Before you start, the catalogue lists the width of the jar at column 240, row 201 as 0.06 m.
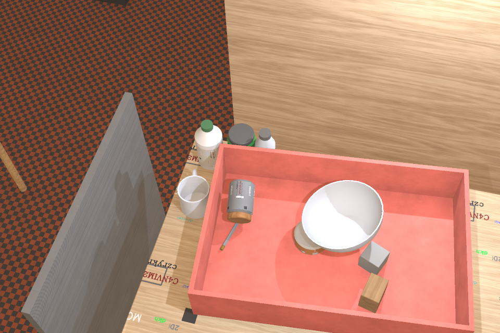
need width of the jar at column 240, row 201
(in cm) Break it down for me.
True size: about 6.0 cm (your figure)
No estimate is needed, so the answer is 6.0 cm.
